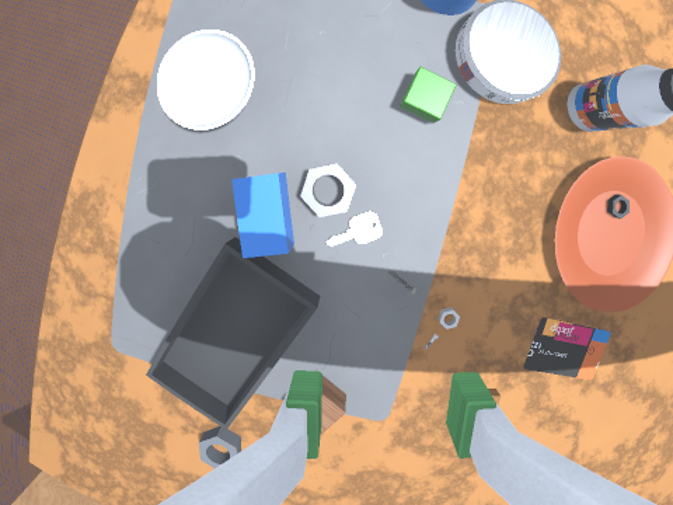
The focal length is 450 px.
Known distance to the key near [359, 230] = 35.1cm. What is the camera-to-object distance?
35.1cm
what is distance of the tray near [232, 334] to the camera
37.2cm
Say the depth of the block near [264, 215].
31.6cm
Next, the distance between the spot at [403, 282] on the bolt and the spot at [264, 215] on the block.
12.4cm
